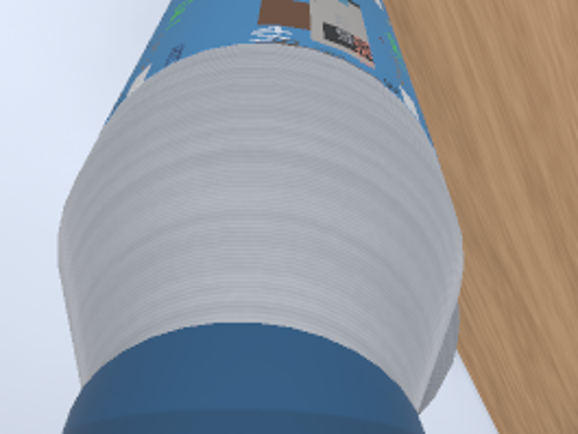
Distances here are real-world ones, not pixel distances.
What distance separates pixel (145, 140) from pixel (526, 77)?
Approximately 11.9 cm

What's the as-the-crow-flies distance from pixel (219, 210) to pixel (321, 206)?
Approximately 0.9 cm

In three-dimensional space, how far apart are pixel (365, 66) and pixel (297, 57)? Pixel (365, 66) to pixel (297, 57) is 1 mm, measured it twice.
It looks closer to 1 cm, so I'd double-check that 1 mm.

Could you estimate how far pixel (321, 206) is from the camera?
Approximately 6.6 cm

